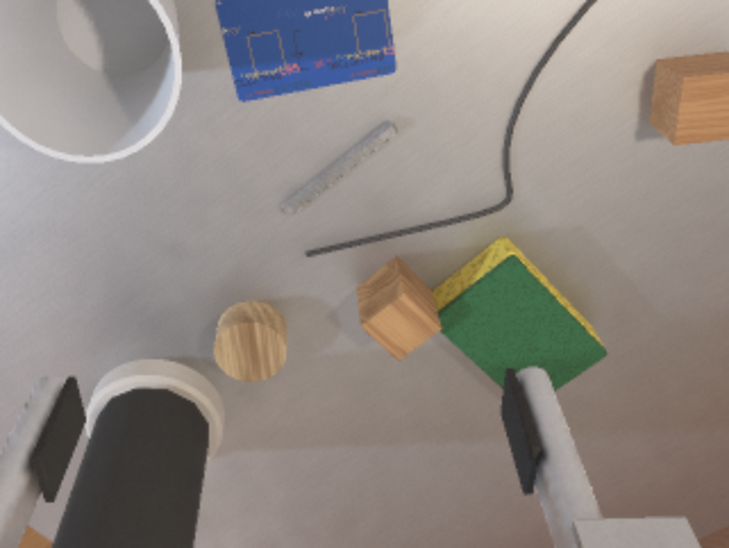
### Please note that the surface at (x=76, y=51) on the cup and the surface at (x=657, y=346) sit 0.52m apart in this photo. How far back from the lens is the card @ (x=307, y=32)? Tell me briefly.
Depth: 0.528m.

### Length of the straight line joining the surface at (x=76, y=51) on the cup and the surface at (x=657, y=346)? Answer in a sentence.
It's 0.52m.

